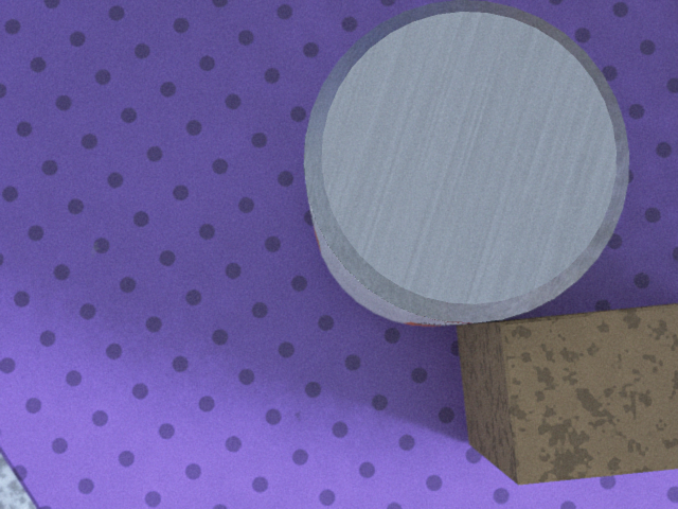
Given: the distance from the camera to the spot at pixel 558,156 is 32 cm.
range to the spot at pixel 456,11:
32.4 cm
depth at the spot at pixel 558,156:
32 cm
